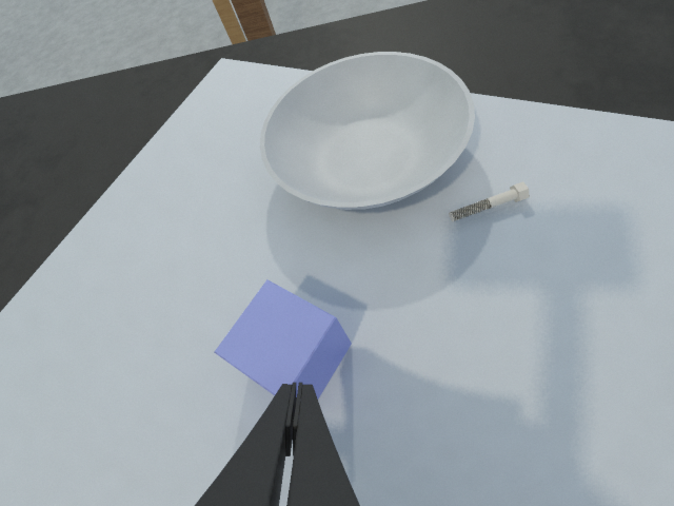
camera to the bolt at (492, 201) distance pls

Approximately 21.1 cm

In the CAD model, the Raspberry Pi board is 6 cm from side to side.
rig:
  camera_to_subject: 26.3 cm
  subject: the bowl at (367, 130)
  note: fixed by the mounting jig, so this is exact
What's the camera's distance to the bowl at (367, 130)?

26.3 cm

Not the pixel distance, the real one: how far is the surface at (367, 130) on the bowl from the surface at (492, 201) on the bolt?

Approximately 10 cm

